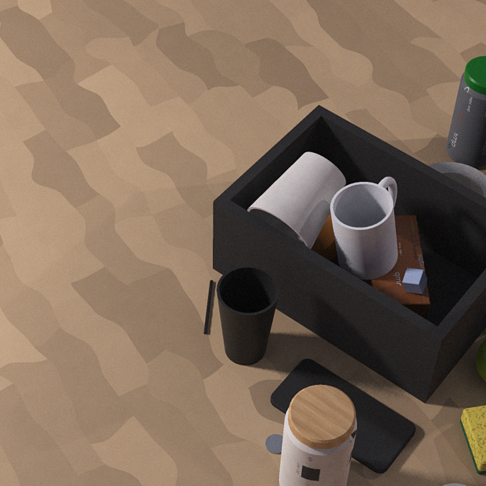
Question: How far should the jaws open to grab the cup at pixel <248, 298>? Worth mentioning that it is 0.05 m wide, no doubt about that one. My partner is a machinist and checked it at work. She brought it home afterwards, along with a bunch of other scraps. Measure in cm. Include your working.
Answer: True size ~ 5.0 cm (as stated)
No estimate is needed, so the answer is 5.0 cm.
